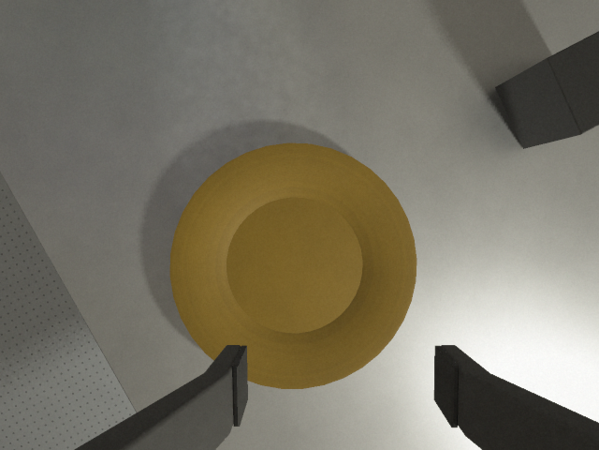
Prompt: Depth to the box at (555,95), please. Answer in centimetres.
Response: 27

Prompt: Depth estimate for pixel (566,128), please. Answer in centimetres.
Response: 27.5

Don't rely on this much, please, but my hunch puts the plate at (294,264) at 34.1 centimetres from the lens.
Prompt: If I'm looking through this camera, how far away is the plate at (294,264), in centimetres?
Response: 31.7

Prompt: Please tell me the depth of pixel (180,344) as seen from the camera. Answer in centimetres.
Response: 31.8

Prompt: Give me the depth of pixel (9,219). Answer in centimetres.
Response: 107.4

